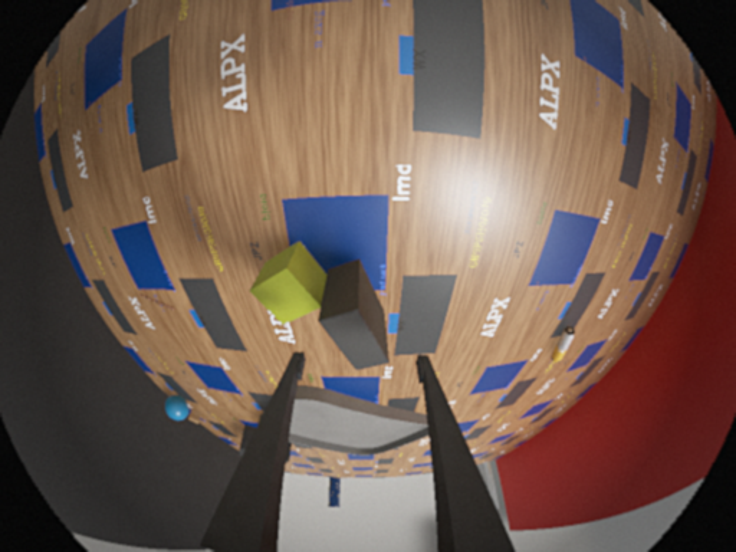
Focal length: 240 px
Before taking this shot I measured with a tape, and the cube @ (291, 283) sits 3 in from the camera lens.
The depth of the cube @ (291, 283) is 3 in.
